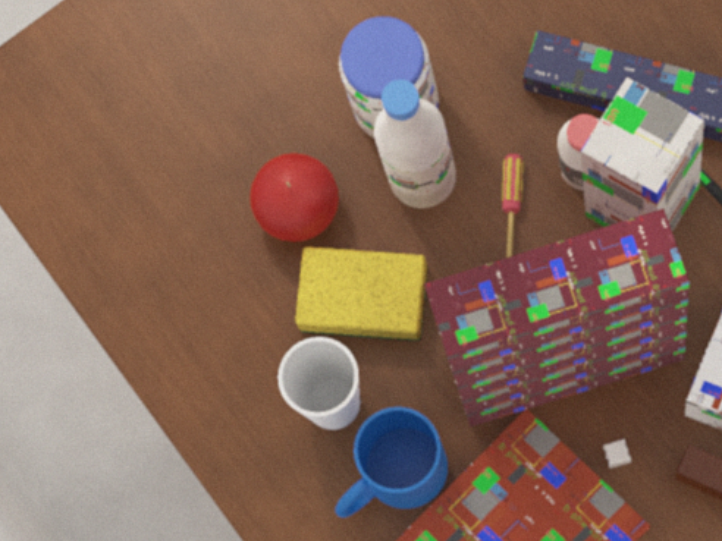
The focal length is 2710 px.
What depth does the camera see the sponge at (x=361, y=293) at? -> 2.37 m
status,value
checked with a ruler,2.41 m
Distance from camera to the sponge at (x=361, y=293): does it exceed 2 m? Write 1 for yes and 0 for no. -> 1
